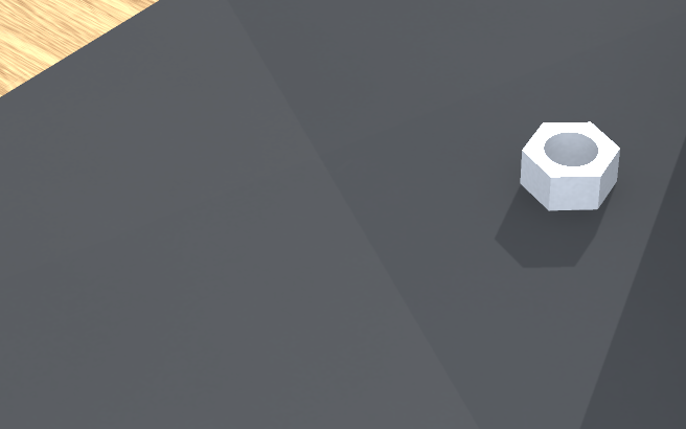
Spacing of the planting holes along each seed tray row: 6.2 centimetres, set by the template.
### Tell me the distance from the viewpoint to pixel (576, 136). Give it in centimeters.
About 30.4 centimetres.

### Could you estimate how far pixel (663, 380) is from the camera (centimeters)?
About 27.4 centimetres.

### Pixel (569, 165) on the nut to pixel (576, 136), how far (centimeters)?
About 0.6 centimetres.

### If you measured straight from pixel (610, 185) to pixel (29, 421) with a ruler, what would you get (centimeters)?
About 9.3 centimetres.

